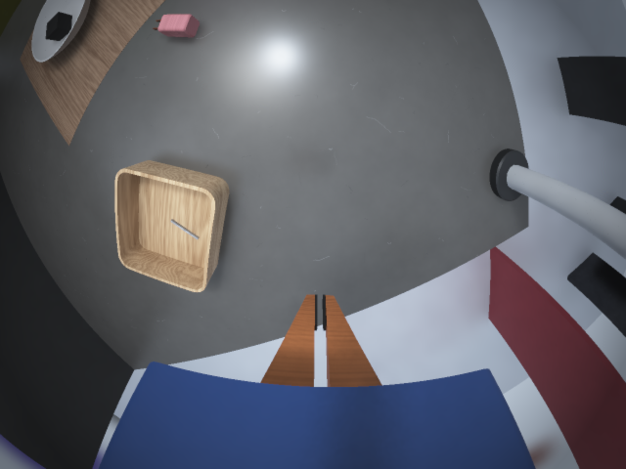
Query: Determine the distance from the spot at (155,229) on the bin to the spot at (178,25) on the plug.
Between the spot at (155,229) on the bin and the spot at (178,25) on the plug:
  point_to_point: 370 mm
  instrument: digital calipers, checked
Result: It comes to 370 mm.
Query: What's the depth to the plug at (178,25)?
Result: It's 234 mm away.
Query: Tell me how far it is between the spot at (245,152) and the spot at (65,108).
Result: It comes to 465 mm.
